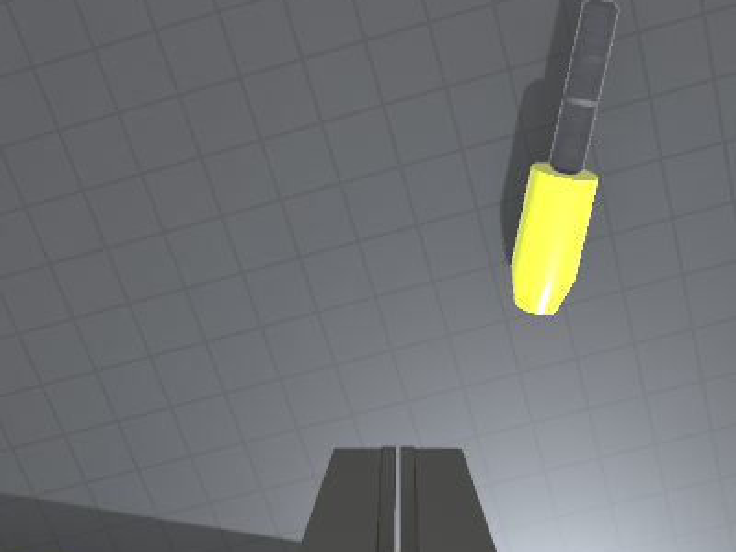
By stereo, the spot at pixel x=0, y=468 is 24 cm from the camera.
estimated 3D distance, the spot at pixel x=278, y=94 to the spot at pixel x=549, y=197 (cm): 5.8
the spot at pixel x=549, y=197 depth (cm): 20.2
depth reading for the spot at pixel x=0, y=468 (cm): 24
